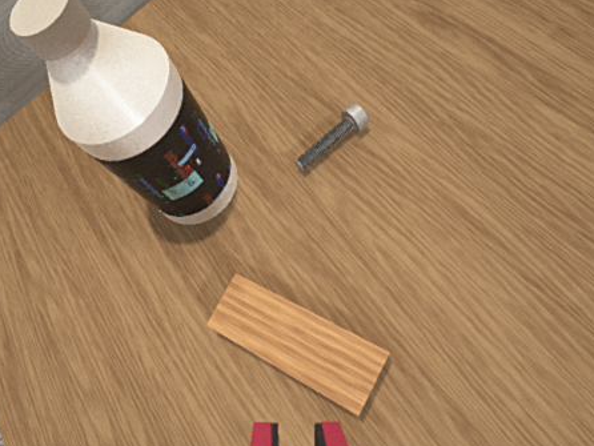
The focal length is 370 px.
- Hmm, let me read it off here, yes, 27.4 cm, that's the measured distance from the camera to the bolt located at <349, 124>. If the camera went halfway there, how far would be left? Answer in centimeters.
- That would be 13.7 cm.
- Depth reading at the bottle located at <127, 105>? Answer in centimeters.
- The range from the camera to the bottle located at <127, 105> is 18.1 cm.
